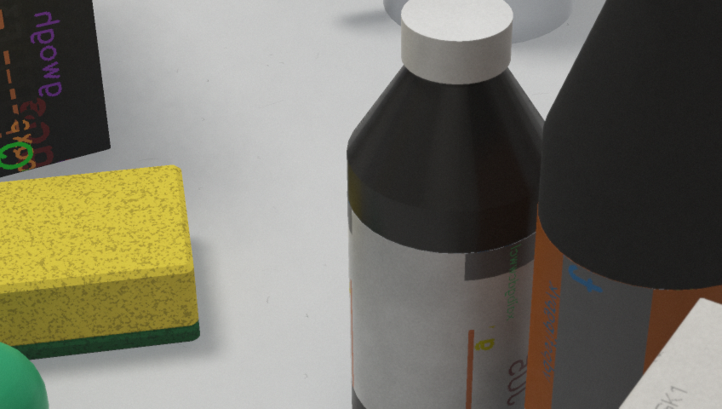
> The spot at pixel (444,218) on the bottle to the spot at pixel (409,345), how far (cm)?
around 4.8 cm
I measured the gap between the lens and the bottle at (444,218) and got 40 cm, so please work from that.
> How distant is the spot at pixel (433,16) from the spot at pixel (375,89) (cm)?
around 23.8 cm
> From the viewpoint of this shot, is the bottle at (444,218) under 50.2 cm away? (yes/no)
yes
